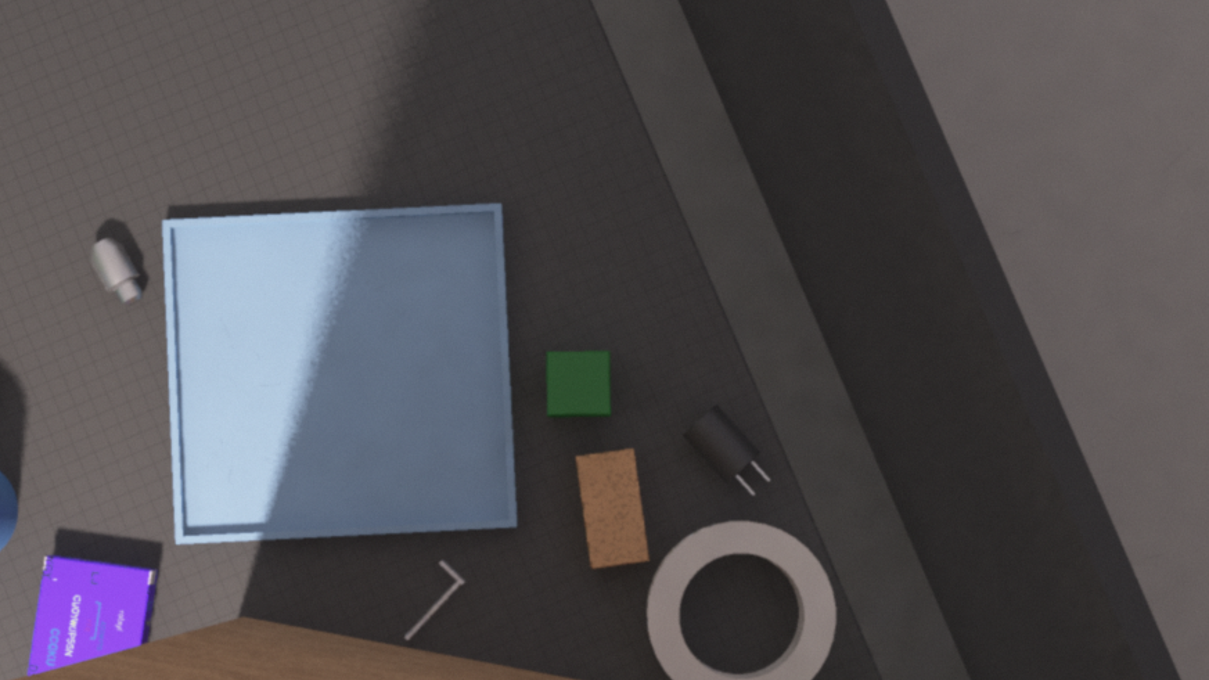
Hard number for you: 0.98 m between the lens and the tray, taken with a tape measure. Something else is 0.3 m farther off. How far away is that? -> 1.28 m.
